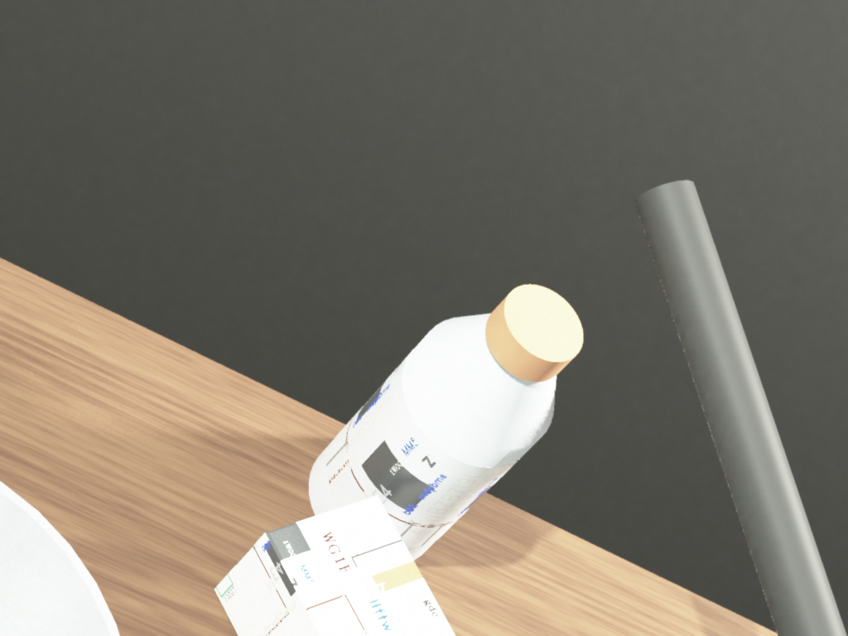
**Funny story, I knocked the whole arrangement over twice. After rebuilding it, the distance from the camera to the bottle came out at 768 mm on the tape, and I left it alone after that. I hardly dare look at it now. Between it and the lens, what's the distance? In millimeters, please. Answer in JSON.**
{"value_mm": 768}

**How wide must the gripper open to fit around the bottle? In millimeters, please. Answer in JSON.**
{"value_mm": 51}

